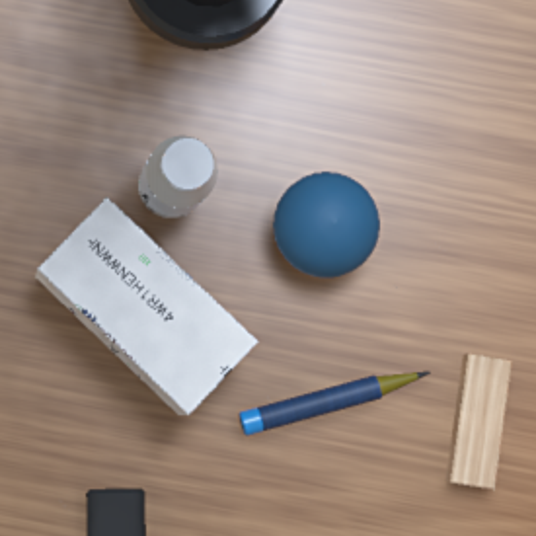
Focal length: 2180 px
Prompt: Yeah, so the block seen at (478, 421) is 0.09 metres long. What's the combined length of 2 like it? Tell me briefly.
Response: Going by the figure you gave, it's 0.18 metres.

